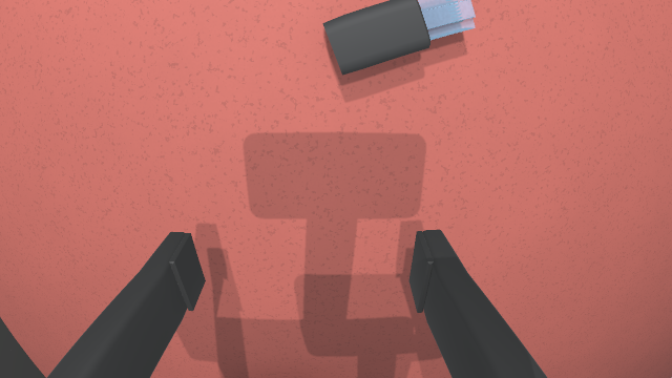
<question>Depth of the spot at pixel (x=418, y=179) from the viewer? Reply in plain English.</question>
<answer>112 millimetres or so.</answer>
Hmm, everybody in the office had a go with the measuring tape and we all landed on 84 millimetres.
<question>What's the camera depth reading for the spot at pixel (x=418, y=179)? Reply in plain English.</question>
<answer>84 millimetres.</answer>
